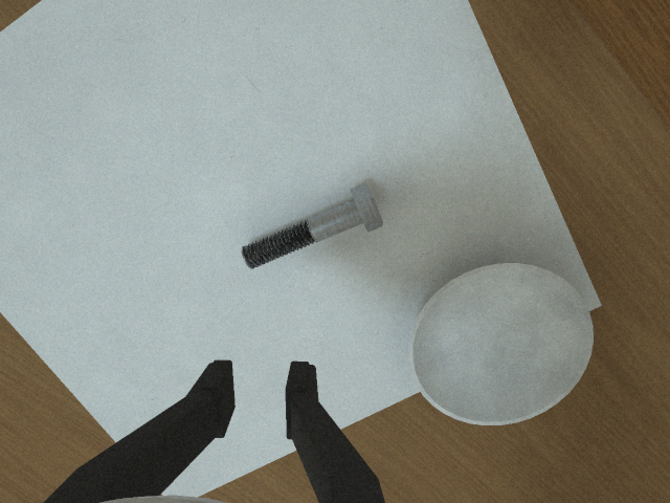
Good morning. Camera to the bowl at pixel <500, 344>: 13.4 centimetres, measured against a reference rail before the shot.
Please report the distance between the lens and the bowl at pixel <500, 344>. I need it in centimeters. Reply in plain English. The bowl at pixel <500, 344> is at a depth of 13.4 centimetres.
